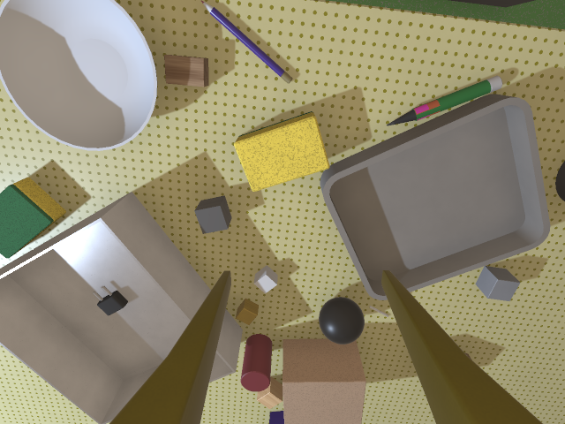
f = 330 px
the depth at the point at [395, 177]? 16.6 inches
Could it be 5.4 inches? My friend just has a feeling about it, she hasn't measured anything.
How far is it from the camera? 16.6 inches
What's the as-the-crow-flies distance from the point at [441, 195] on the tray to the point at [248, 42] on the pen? 12 inches
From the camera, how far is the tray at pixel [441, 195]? 17 inches
